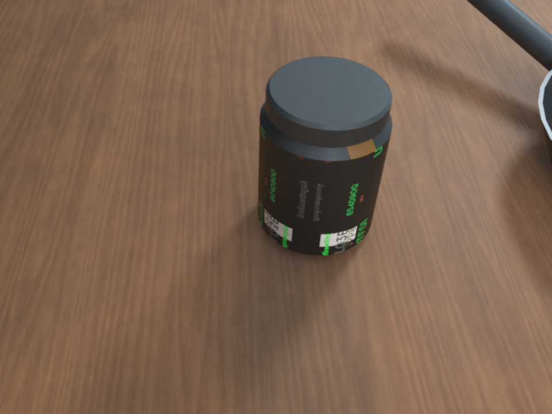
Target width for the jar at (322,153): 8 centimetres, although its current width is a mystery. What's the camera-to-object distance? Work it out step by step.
Physical span ≈ 7.2 cm
Endpoints: (259, 142), (383, 169)
Span in pixels = sqrt((383 - 259)^2 + (169 - 142)^2) = 127 px
Focal length ≈ 600 px
Depth = focal length * physical span / span in pixels = 600 * 7.2 / 127 = 34.0 cm
